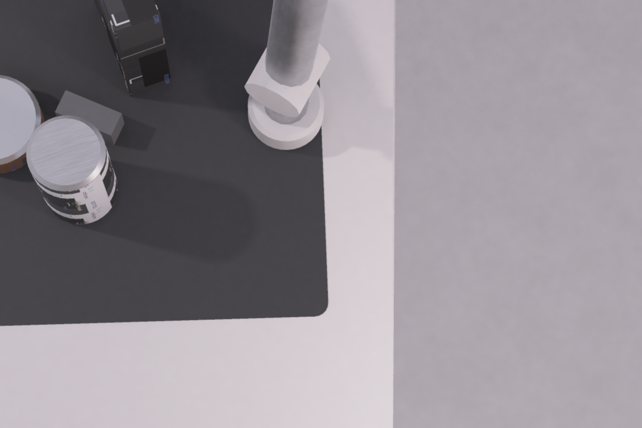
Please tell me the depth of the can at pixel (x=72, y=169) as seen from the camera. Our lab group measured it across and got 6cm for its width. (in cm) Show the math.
Actual size = 6.0 cm (your figure)
Opposite edges: (37, 184), (108, 155)
Size in pixels = sqrt((108 - 37)^2 + (184 - 155)^2) = 77 px
Focal length: about 1620 px
Depth = focal length * actual size / size in pixels = 1620 * 6.0 / 77 = 126.2 cm
